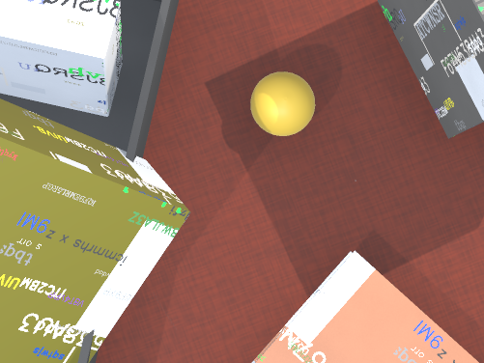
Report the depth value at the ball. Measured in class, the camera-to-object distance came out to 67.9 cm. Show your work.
Distance = 67.9 cm (your figure)
There's nothing to calculate: the depth is 67.9 cm.
